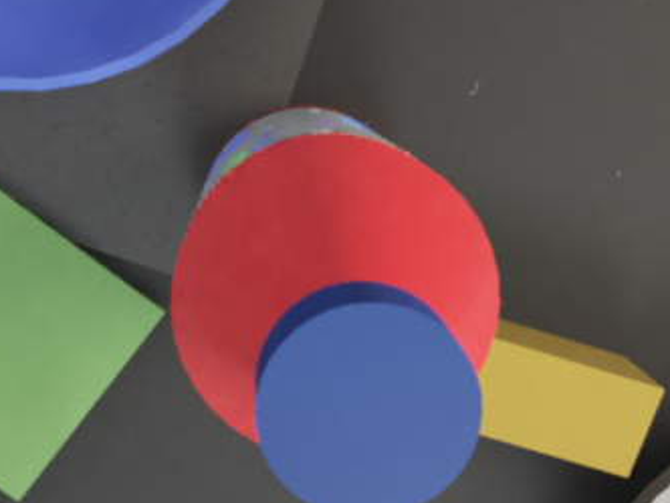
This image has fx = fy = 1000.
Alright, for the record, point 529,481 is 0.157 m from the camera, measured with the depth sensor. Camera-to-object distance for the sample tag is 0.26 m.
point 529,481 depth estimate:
0.157 m
